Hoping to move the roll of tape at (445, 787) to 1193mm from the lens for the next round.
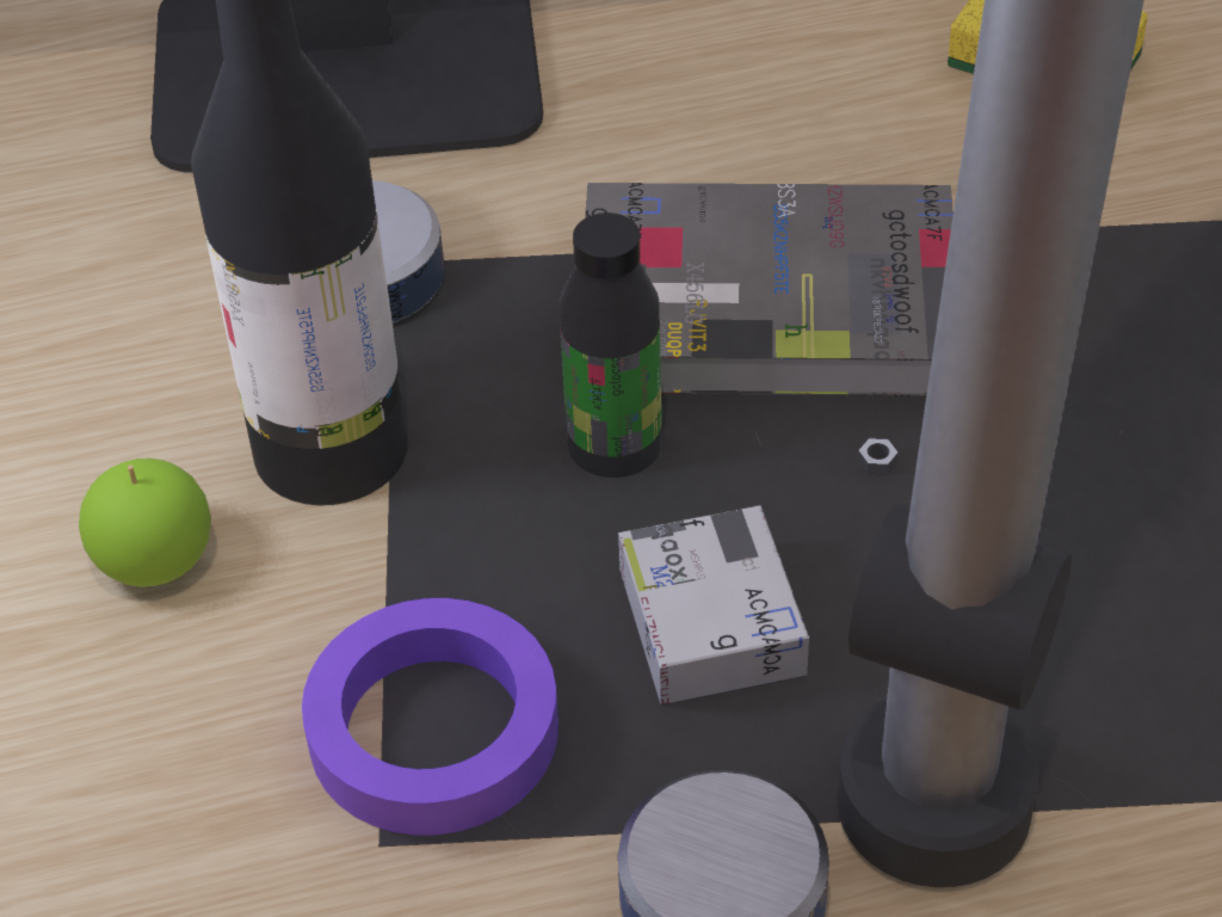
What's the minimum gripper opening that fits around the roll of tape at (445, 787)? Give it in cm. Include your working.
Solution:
Distance ≈ 98.3 cm
Endpoints: (306, 735), (556, 697)
Size in the image = √((556 − 306)² + (735 − 697)²) = 253 px
Focal length ≈ 2290 px
Actual size = distance × size in the image / focal length = 98.3 × 253 / 2290 = 10.9 cm
